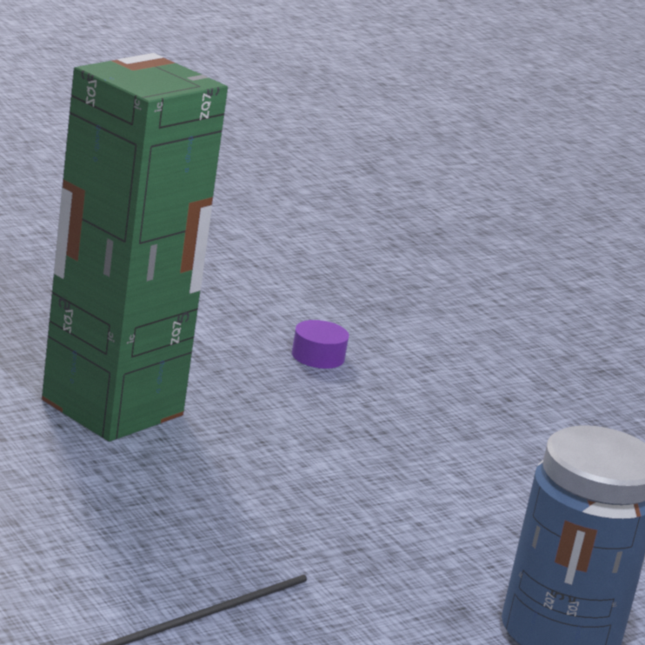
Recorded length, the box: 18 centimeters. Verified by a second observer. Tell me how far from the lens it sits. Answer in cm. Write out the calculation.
True size ≈ 18.0 cm (as stated)
Opposite edges: (114, 439), (153, 53)
Size in the image = √((153 - 114)² + (439 - 53)²) = 388 px
Focal length ≈ 1910 px
Depth = focal length × true size / size in the image = 1910 × 18.0 / 388 = 88.6 cm
